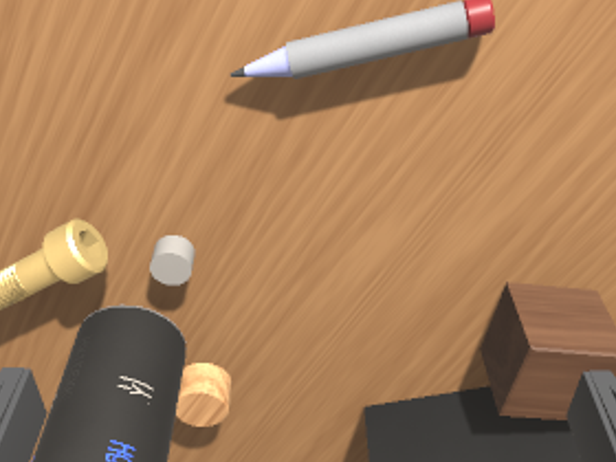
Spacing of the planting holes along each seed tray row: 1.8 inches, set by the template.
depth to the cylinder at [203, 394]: 13.4 inches
